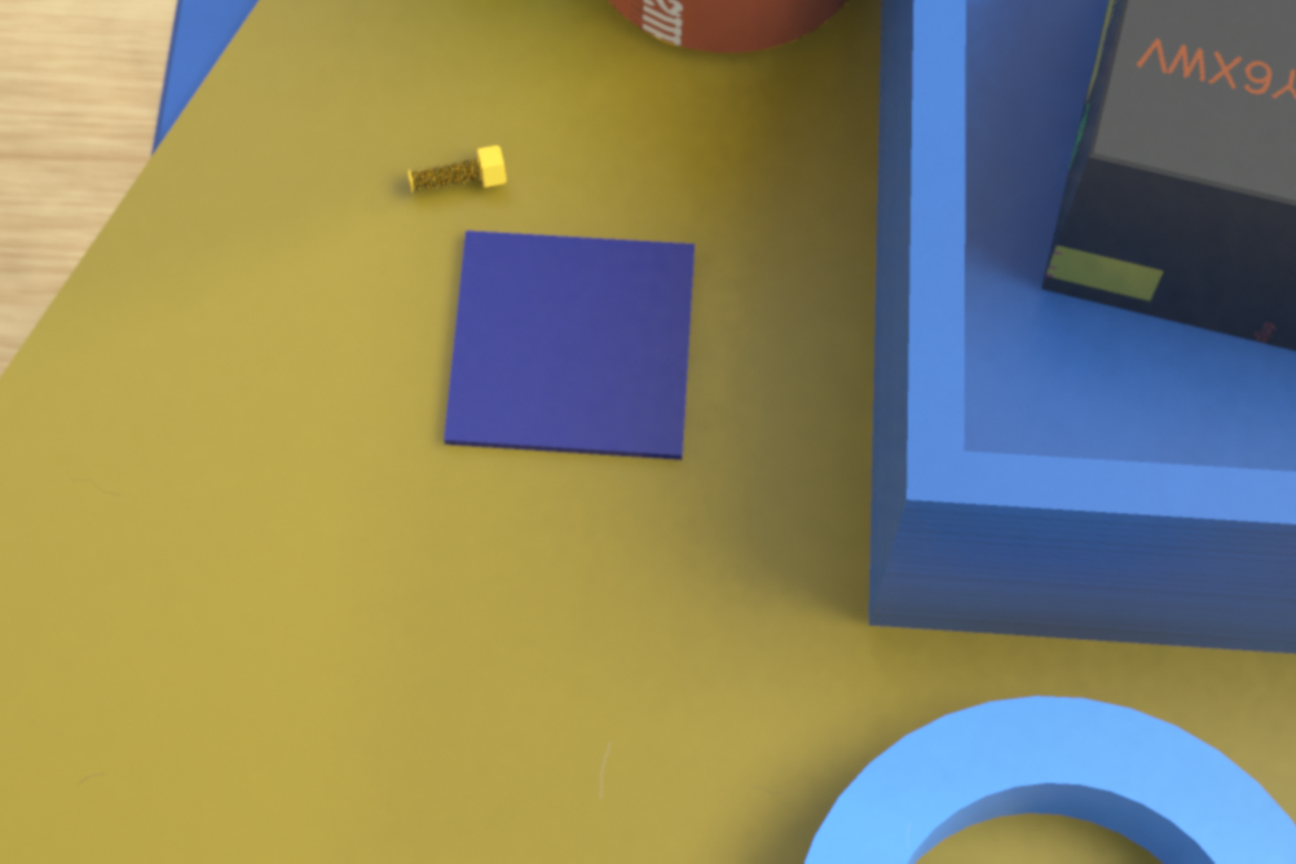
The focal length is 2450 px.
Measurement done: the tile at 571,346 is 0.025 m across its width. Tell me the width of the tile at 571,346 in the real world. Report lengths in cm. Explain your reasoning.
True size ≈ 2.5 cm (from the question)
There's nothing to calculate: the width is 2.5 cm.
